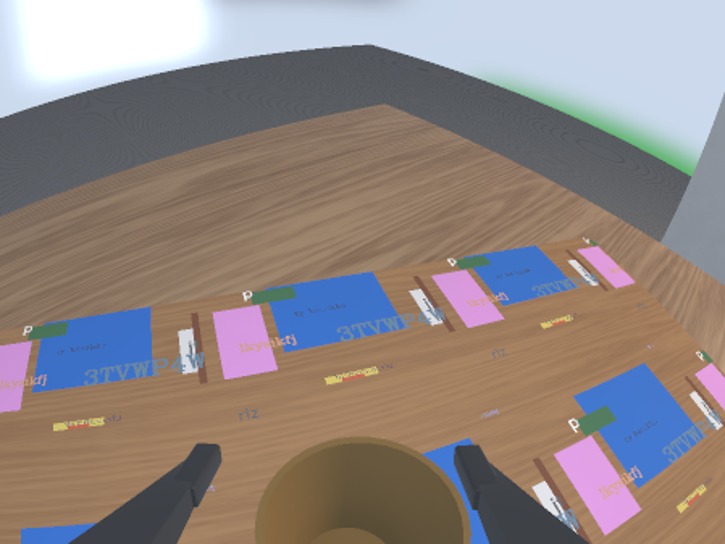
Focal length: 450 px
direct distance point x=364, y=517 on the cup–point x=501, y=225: 36 cm
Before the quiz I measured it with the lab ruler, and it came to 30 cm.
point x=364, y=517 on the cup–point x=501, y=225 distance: 30 cm
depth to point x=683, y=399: 25 cm
